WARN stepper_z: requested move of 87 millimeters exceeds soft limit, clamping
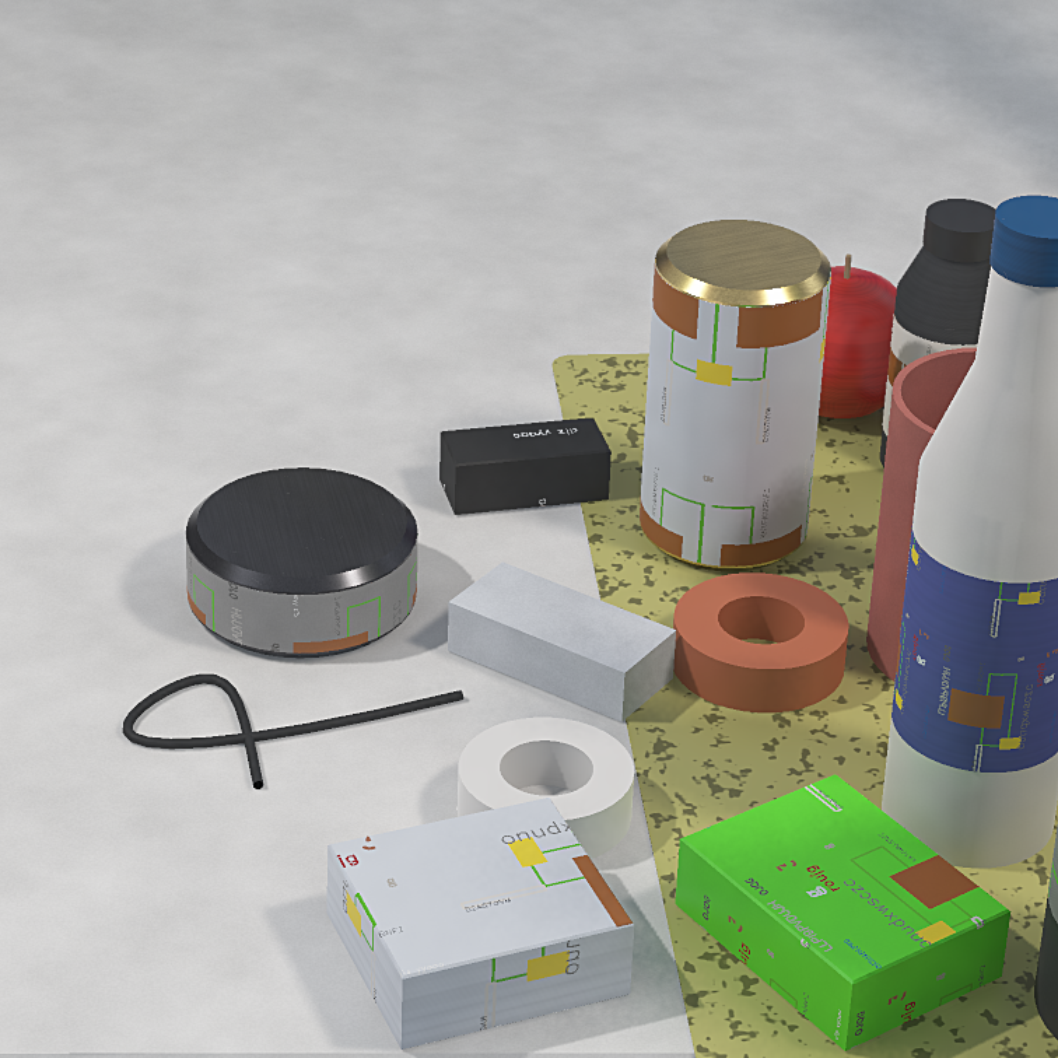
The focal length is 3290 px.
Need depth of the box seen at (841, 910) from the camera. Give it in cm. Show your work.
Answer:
True span ~ 9.4 cm
Opposite edges: (737, 816), (949, 1000)
Apparent span = sqrt((949 - 737)**2 + (1000 - 816)**2) = 281 px
Distance = focal length * true span / apparent span = 3290 * 9.4 / 281 = 110.1 cm
